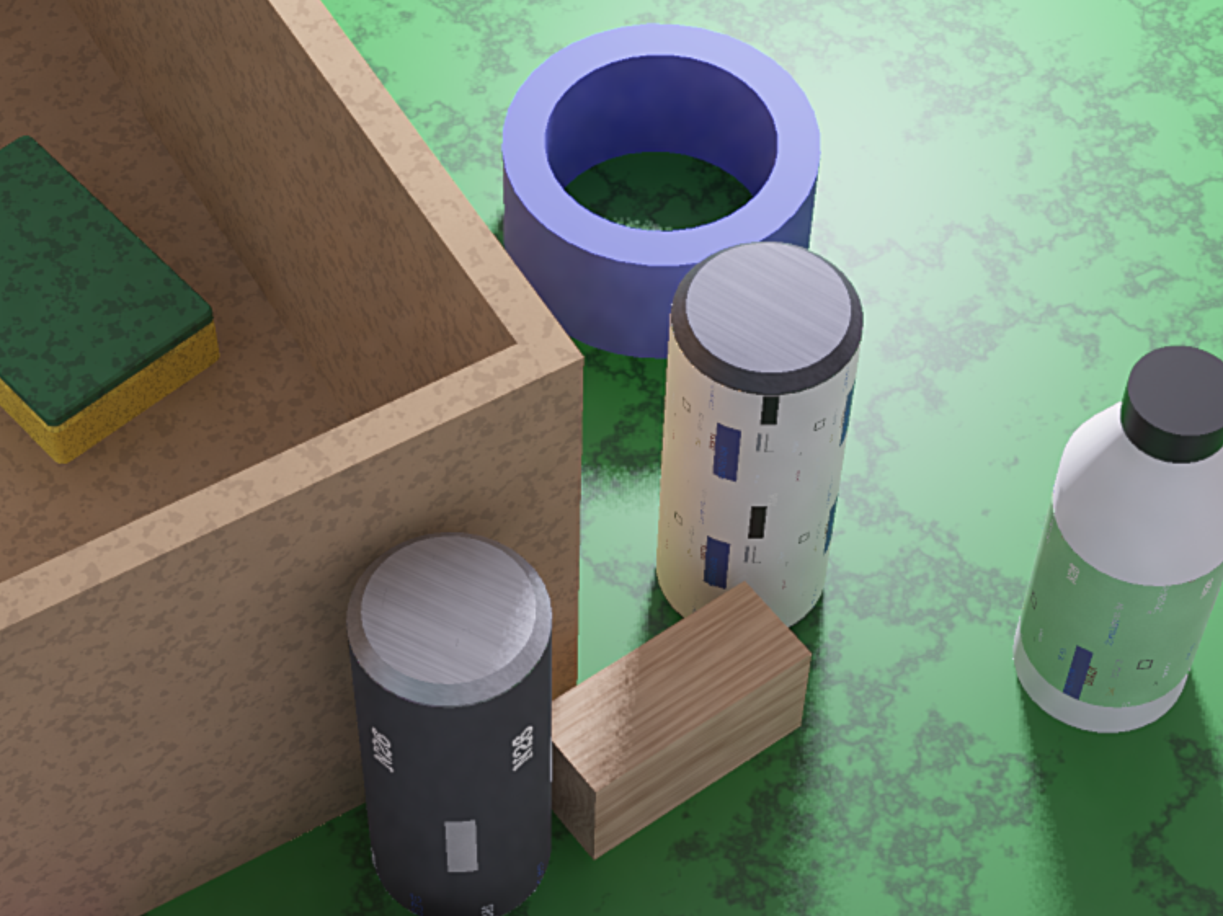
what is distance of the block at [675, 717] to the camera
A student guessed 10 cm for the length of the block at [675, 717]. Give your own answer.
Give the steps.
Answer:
Real size ≈ 8.4 cm
Opposite edges: (552, 794), (794, 636)
Size in the image = √((794 − 552)² + (794 − 636)²) = 289 px
Focal length ≈ 2870 px
Distance from the camera = focal length × real size ÷ size in the image = 2870 × 8.4 ÷ 289 = 83.4 cm
